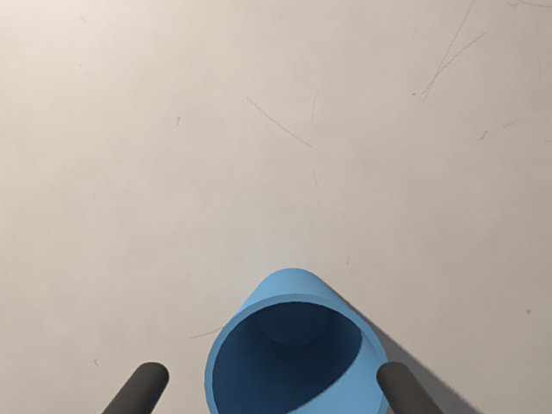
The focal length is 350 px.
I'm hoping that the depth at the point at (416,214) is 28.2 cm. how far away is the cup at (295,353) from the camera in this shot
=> 20.2 cm
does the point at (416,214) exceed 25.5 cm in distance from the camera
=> No
